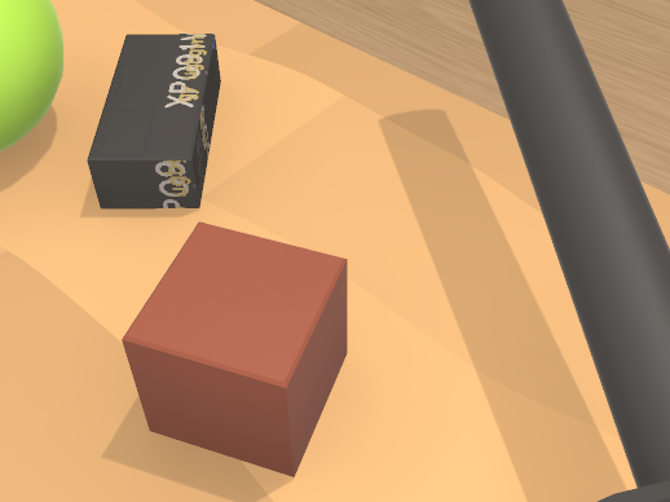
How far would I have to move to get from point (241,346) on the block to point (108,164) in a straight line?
Roughly 3.6 in.
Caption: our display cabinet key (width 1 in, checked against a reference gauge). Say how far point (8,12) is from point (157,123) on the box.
Roughly 2 in.
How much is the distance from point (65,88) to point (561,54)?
Roughly 7 in.
